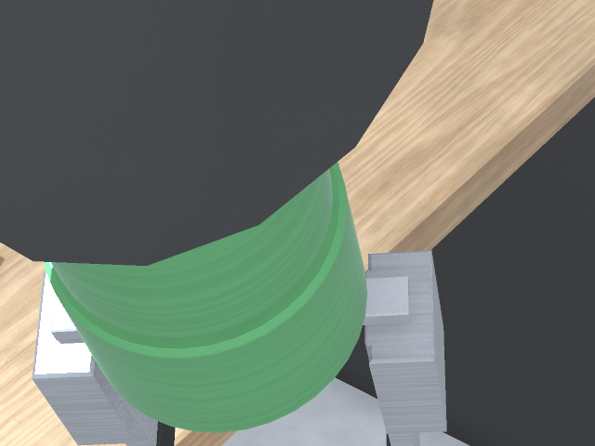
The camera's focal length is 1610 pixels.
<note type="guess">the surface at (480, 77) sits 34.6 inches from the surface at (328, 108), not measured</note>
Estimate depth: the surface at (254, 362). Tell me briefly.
Maybe 15.4 inches.
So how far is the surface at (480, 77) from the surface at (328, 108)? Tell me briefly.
Roughly 25.6 inches.
